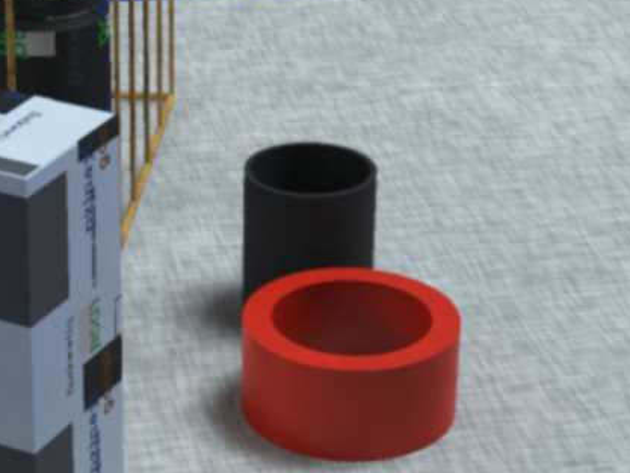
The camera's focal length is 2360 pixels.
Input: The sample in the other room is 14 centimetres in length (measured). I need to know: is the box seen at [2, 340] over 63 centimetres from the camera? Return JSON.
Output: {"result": true}
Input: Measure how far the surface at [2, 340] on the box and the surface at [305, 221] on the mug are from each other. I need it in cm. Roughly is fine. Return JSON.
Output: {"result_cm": 28}
